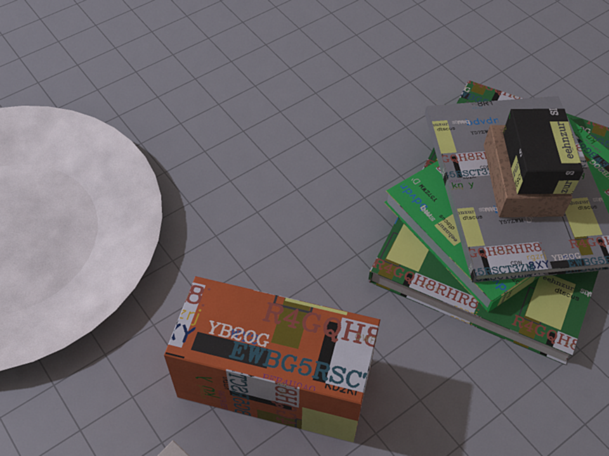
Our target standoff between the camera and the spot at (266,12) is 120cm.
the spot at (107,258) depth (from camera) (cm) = 60.2
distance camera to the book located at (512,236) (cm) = 57.7
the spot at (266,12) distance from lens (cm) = 78.8
